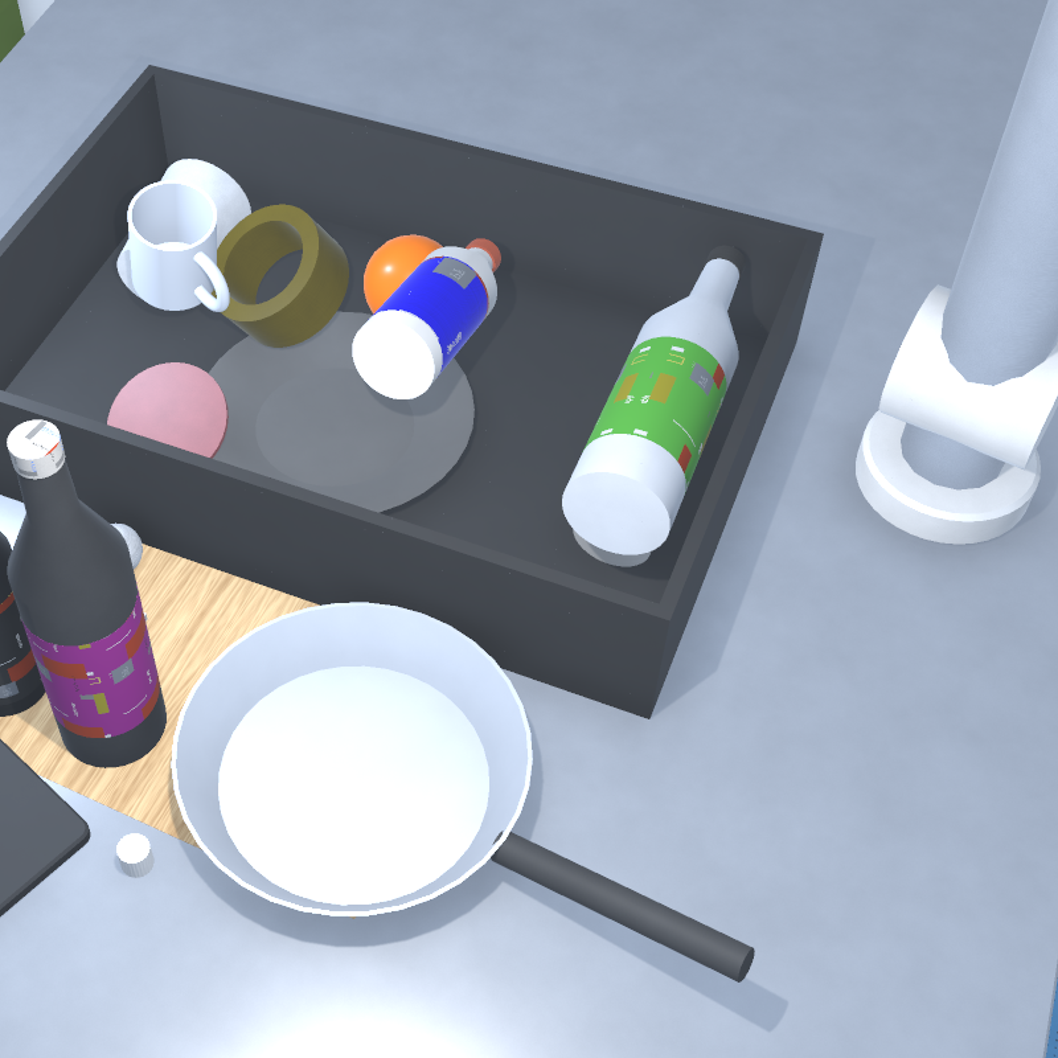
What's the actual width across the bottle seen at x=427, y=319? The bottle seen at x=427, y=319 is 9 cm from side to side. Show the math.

Physical size ≈ 9.0 cm, as given
There's nothing to calculate: the width is 9.0 cm.
